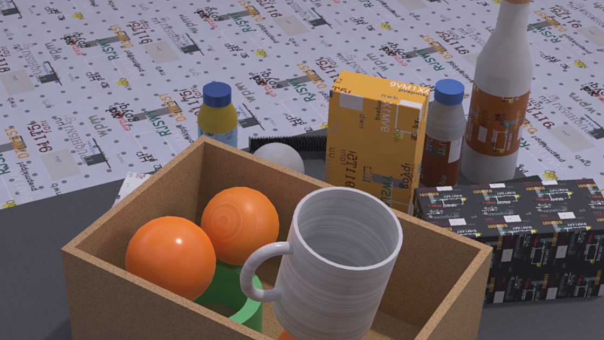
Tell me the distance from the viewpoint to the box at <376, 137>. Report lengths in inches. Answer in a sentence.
Along the camera's viewing axis, the box at <376, 137> is 40.5in out.

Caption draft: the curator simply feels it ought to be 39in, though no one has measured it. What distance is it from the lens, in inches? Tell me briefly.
The depth of the box at <376, 137> is 40.5in.

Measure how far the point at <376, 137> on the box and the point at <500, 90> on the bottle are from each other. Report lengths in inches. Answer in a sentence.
In the real scene, the point at <376, 137> on the box and the point at <500, 90> on the bottle are separated by 6.5in, point to point.

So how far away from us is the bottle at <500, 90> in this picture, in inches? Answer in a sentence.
The range from the camera to the bottle at <500, 90> is 43.9in.

